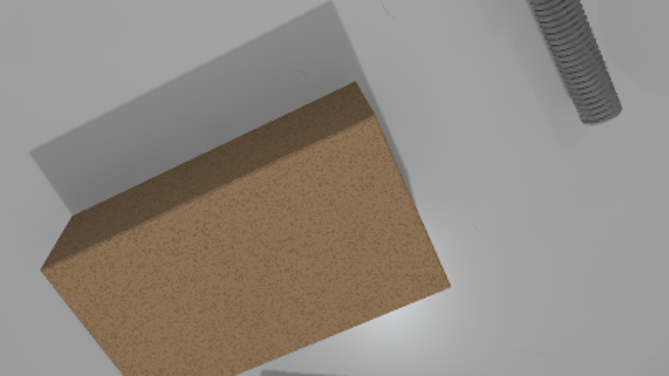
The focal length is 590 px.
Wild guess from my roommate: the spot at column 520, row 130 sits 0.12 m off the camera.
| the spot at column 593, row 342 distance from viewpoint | 0.32 m |
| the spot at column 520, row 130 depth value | 0.262 m |
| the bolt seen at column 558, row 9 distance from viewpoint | 0.222 m |
